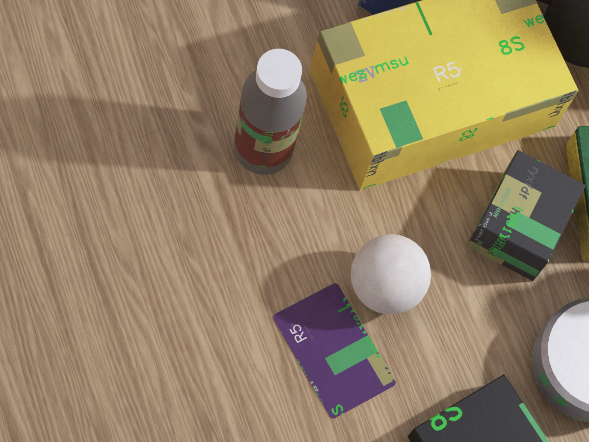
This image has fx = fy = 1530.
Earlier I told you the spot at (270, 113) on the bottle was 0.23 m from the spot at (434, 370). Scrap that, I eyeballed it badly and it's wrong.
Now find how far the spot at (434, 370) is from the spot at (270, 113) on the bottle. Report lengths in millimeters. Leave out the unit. 221
